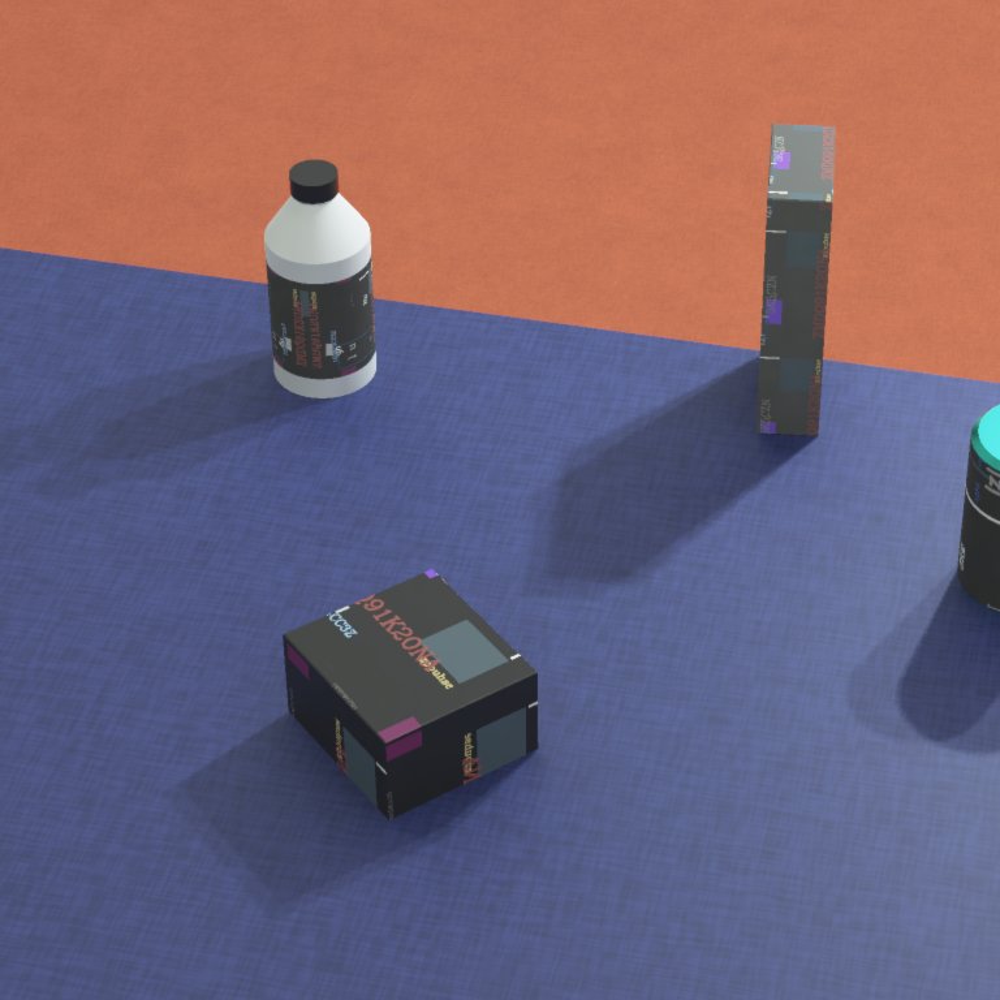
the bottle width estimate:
0.07 meters
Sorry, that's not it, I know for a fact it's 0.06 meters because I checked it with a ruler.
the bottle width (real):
0.06 meters
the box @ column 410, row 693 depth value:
1.58 meters
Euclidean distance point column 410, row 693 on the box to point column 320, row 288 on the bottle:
0.32 meters
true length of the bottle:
0.14 meters
